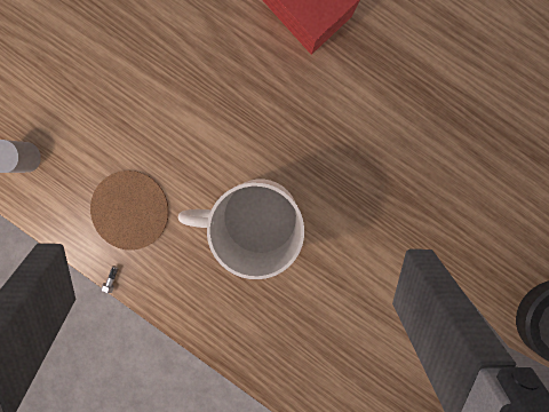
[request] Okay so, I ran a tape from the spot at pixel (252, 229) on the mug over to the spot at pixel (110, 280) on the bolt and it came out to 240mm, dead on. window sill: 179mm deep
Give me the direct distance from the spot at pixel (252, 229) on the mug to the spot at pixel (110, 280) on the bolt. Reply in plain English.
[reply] I get 240mm.
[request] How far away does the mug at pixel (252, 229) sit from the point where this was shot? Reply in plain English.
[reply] It's 611mm away.
